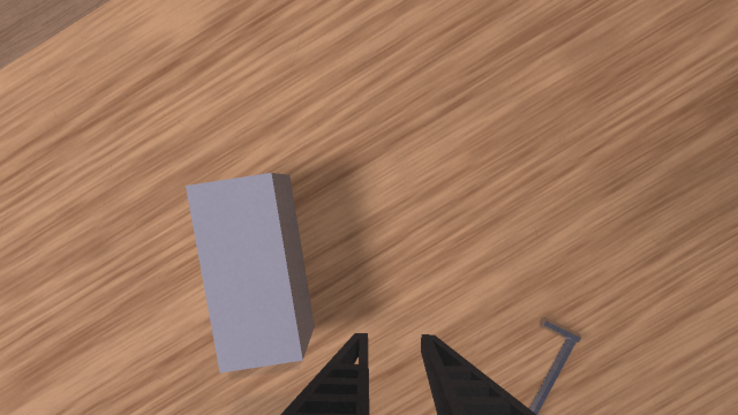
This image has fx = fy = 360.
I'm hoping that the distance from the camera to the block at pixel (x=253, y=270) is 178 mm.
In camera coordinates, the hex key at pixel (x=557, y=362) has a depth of 251 mm.
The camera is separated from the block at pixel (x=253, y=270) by 200 mm.
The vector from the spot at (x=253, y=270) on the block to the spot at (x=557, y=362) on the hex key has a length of 214 mm.
